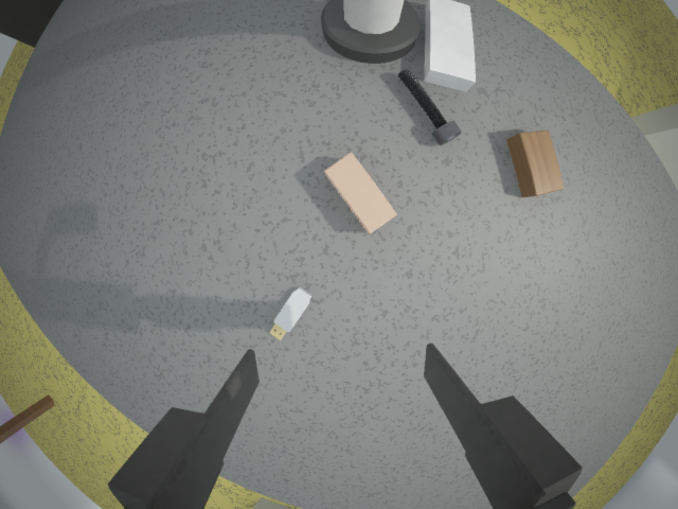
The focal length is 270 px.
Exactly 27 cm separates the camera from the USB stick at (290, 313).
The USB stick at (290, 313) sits 27 cm from the camera.
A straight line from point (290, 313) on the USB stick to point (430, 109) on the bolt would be 25 cm long.
